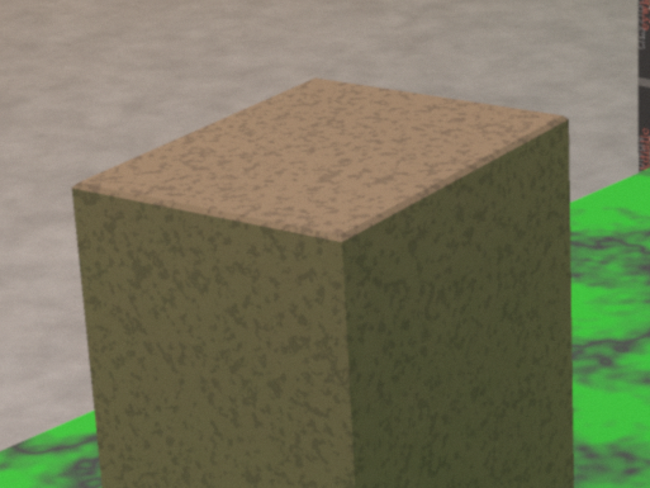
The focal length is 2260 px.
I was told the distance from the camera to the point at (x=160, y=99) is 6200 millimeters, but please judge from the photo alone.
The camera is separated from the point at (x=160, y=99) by 2966 millimeters.
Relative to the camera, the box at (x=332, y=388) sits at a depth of 353 millimeters.
